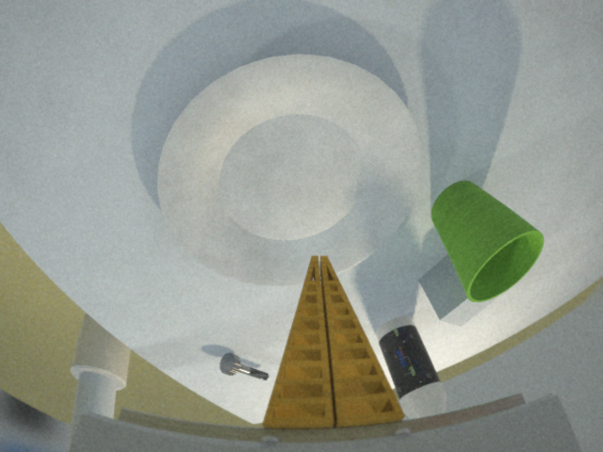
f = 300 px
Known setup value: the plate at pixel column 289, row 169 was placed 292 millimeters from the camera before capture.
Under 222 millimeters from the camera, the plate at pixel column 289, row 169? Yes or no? no
